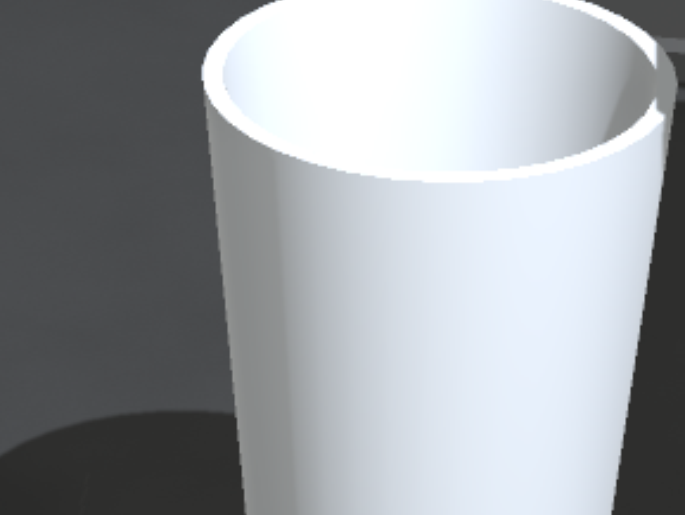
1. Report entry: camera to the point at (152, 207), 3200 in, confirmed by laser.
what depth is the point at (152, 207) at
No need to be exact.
About 46 in, going by the photo. Is 3200 in a typo?
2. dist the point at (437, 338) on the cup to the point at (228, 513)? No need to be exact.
about 5 in
